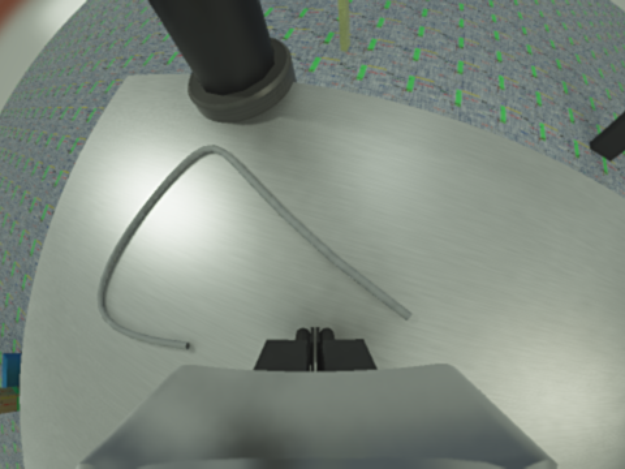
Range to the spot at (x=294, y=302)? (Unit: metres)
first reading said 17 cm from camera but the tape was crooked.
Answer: That's 0.168 m.
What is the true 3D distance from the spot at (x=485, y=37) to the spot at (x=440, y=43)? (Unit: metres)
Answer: Looks like 0.341 m.
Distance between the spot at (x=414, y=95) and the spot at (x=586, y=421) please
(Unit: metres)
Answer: It's about 1.246 m.
